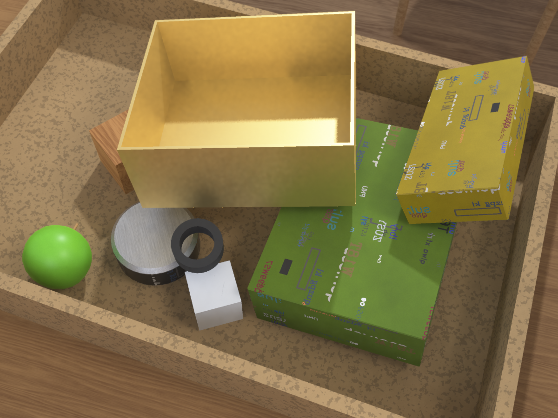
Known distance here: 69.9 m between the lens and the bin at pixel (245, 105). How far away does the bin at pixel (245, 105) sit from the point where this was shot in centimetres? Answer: About 69.9 centimetres, going by the photo. Is 69.9 m a typo?
